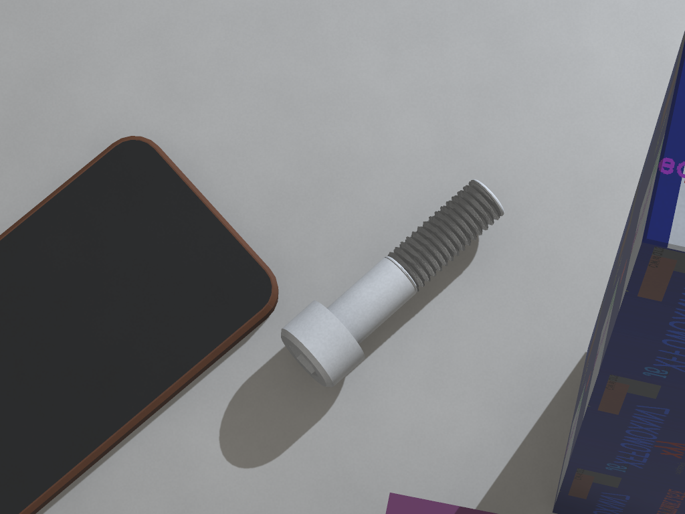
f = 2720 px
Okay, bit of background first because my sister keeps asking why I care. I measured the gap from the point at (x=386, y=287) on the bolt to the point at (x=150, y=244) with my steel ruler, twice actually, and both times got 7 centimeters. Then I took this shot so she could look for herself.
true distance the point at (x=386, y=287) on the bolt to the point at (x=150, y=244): 7 centimeters.
